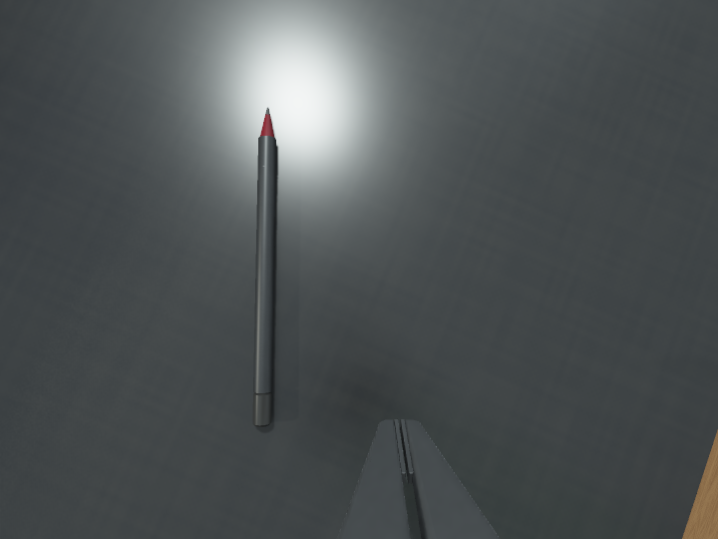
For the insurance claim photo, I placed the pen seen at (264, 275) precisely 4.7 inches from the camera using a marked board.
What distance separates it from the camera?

4.7 inches.

